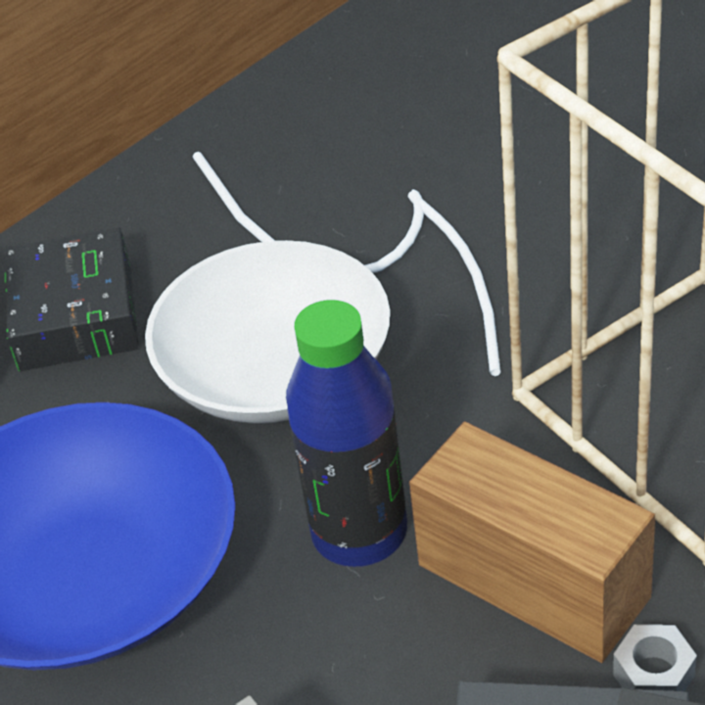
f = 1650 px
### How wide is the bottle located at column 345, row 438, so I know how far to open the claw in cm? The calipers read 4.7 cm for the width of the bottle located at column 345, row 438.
4.7 cm

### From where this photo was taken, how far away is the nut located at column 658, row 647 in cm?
75.1 cm

